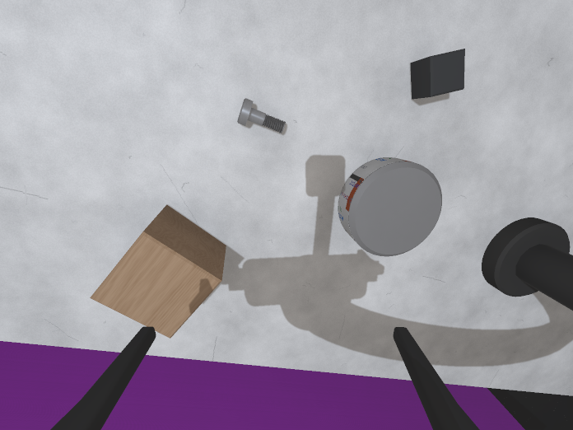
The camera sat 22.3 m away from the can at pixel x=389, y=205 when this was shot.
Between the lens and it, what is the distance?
I think there's been a mix-up: it looks like 22.3cm, not 22.3 m.

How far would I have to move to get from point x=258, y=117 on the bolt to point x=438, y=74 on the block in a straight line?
about 13.7cm

